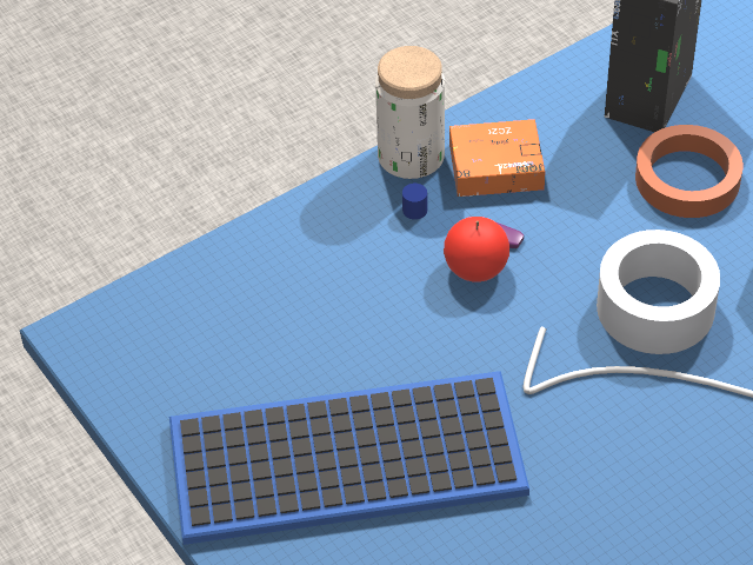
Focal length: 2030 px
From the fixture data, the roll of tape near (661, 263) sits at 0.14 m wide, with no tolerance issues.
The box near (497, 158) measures 0.11 m across.
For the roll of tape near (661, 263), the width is 0.14 m.
